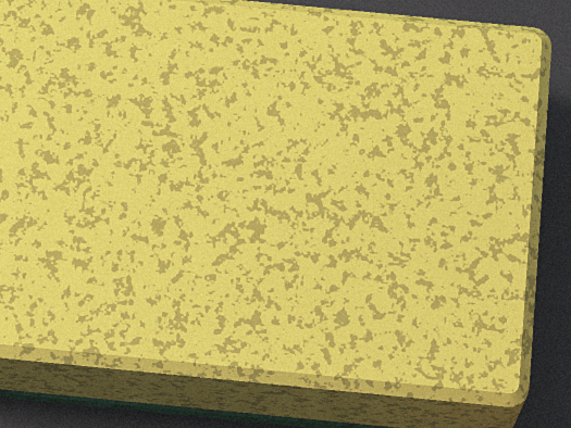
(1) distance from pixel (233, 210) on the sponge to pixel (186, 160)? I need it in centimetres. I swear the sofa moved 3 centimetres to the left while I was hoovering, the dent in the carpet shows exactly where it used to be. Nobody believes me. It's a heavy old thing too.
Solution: 1.3
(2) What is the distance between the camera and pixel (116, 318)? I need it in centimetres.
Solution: 53.4
